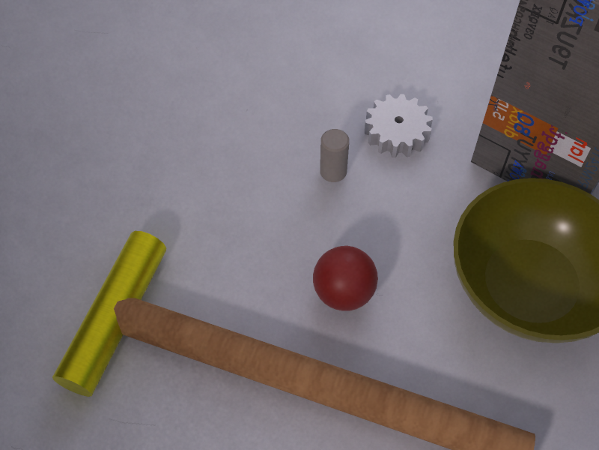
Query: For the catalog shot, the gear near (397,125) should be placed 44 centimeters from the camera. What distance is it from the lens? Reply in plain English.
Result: The distance between the lens and the gear near (397,125) is 59.5 centimeters.
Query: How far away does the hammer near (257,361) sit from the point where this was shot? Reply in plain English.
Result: The hammer near (257,361) is at a depth of 48.8 centimeters.
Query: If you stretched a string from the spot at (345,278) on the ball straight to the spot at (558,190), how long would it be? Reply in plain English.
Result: The segment joining the spot at (345,278) on the ball and the spot at (558,190) has a length of 16.3 centimeters.
